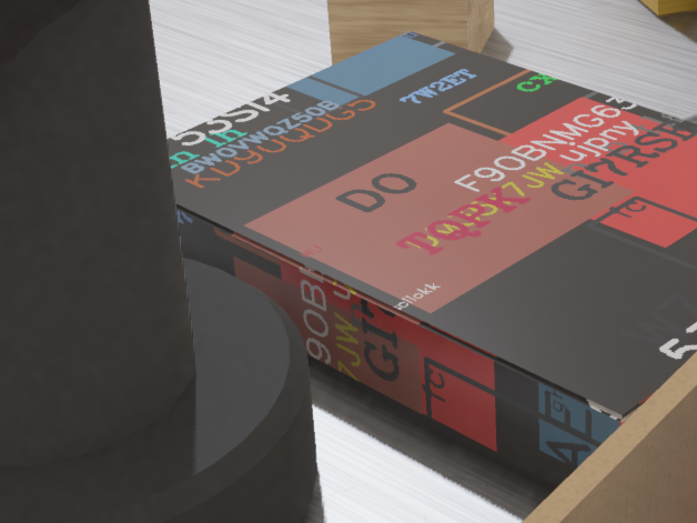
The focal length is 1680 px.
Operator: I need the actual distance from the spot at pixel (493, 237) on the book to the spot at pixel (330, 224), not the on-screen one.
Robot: roughly 1.8 in
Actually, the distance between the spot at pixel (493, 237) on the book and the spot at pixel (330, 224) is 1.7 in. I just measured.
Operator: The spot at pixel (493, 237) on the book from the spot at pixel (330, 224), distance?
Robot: 1.7 in
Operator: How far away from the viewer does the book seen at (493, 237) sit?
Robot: roughly 16.8 in
